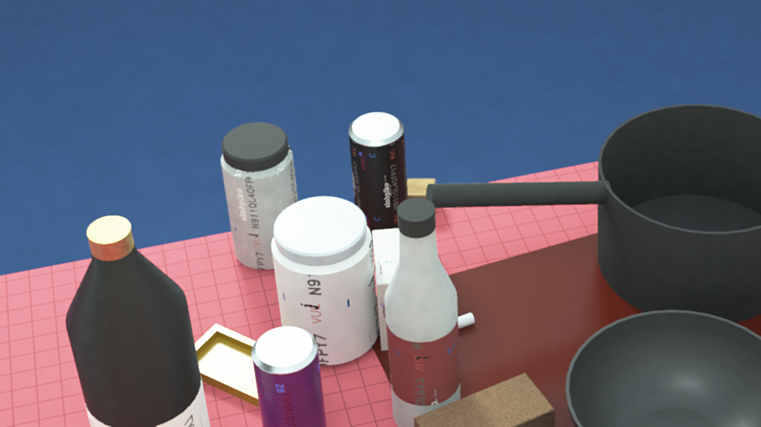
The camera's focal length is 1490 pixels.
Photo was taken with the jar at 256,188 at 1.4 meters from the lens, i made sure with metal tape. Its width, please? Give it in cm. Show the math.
Distance = 140.0 cm (your figure)
Edges: (227, 200), (296, 191)
Size in the image = √((296 - 227)² + (200 - 191)²) = 70 px
Actual size = distance · size in the image / focal length = 140.0 · 70 / 1490 = 6.6 cm
